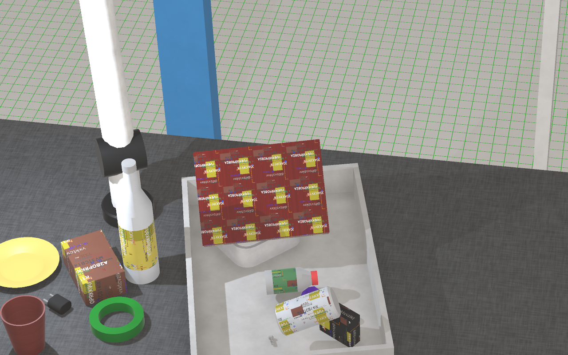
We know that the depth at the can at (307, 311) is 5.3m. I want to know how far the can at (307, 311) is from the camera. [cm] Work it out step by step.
Distance from the camera ≈ 530.0 cm (given)
No estimate is needed, so the answer is 530.0 cm.
